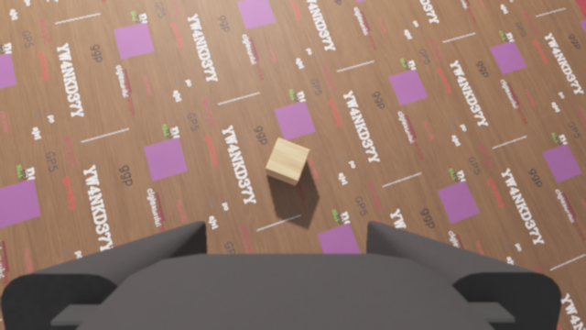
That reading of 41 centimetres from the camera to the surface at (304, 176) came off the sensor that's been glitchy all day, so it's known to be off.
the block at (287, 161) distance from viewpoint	37.1 centimetres
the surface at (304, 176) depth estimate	41.7 centimetres
